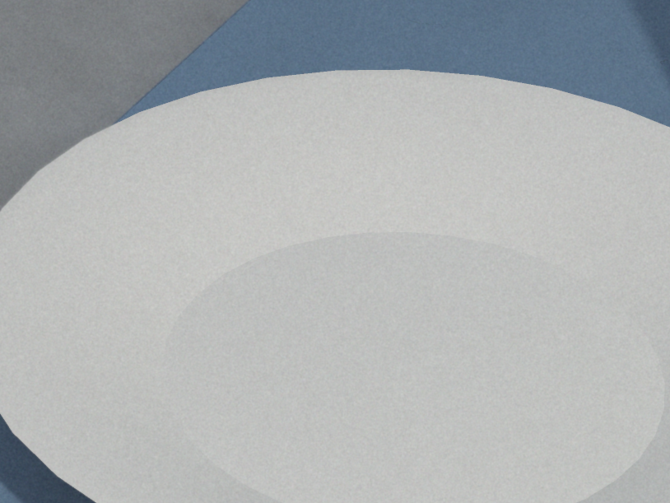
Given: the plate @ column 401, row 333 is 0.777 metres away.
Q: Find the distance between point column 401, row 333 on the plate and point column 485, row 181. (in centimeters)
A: 4.7 centimeters
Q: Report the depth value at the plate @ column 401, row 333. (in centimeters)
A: 77.7 centimeters
